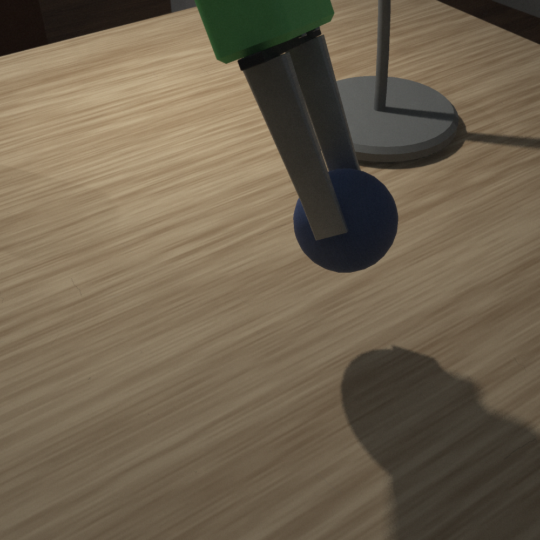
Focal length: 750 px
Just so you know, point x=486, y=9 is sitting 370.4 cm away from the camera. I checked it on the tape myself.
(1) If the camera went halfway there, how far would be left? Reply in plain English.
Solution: Going by the figure you gave, it's 185.2 cm.
